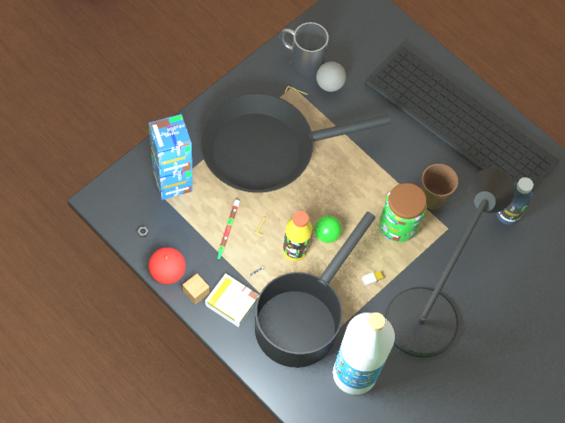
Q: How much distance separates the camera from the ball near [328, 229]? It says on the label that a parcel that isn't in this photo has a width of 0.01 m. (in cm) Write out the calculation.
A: True size ≈ 5.5 cm
Edges: (315, 229), (341, 229)
Size in pixels = 341 - 315 = 26 px
Focal length ≈ 1150 px
Distance from the camera = focal length · true size / size in pixels = 1150 · 5.5 / 26 = 243.3 cm
